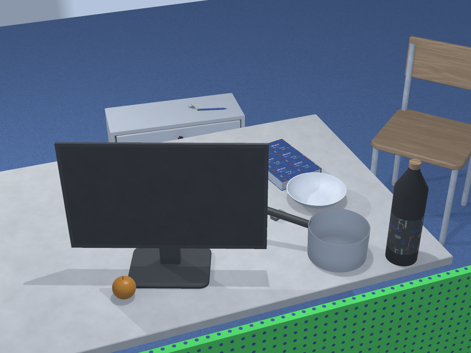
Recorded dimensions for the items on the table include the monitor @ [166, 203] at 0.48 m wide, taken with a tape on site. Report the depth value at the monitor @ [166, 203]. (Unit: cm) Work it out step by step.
Real size ≈ 48.0 cm (given)
Edges: (66, 215), (267, 215)
Size in pixels = 267 − 66 = 201 px
Focal length ≈ 730 px
Distance = focal length × real size / size in pixels = 730 × 48.0 / 201 = 174.3 cm
